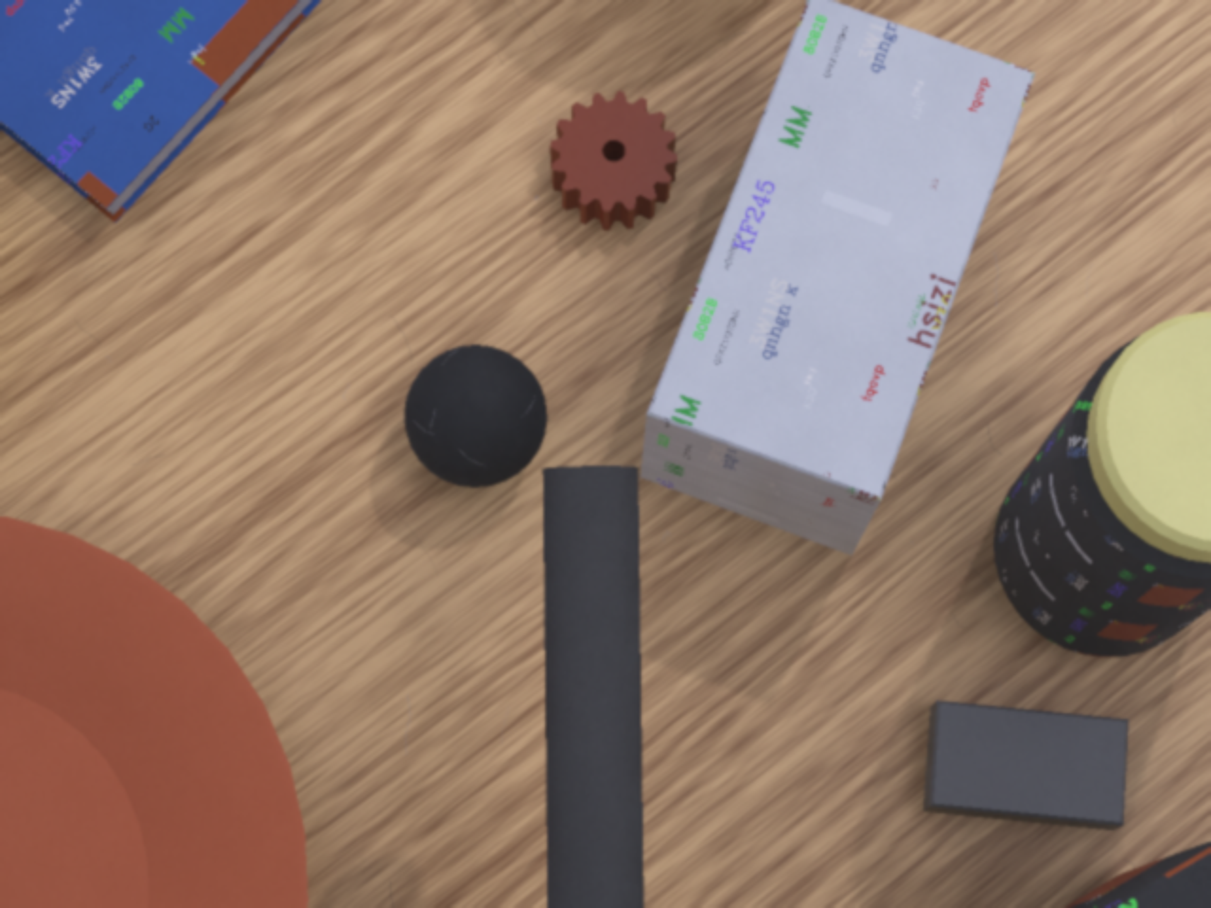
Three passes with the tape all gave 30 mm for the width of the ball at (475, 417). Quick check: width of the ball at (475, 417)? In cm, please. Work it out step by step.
Physical span = 3.0 cm (from the question)
No estimate is needed, so the answer is 3.0 cm.
